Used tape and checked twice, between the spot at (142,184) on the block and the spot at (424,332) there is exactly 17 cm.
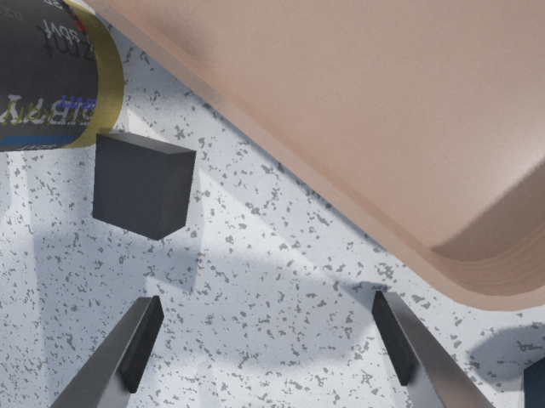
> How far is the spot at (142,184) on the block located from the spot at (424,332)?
17 cm.
